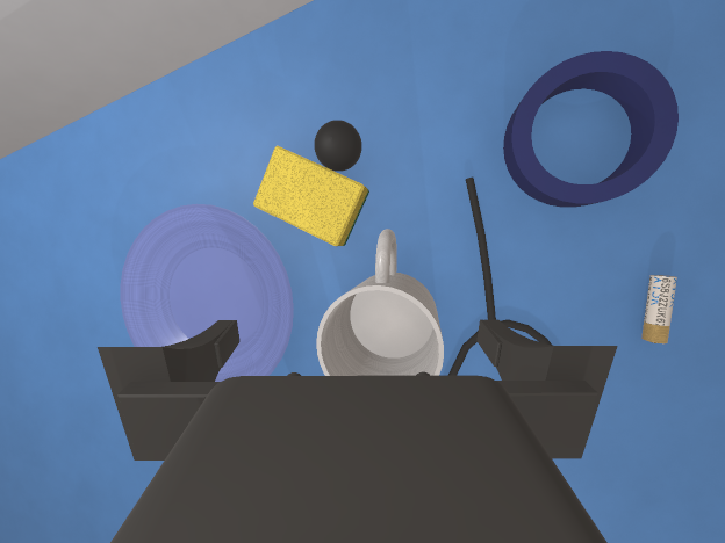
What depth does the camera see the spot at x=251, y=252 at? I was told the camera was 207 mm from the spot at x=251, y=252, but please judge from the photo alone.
Estimated at 288 mm.

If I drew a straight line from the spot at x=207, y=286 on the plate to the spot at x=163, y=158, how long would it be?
Around 139 mm.

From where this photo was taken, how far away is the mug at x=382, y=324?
It's 276 mm away.

